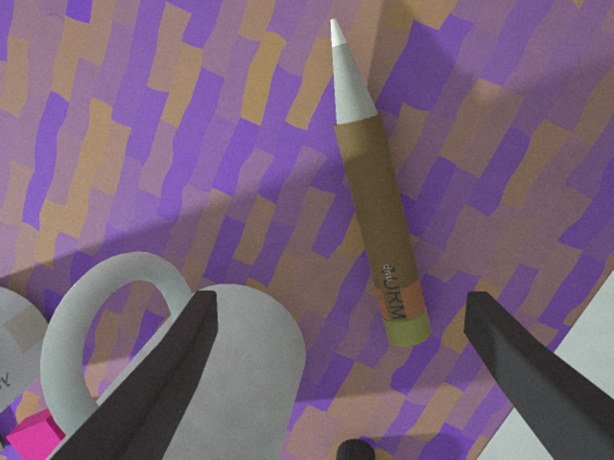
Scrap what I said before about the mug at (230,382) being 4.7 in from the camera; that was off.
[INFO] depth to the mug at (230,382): 6.3 in
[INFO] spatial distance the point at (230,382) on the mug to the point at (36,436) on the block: 5.9 in
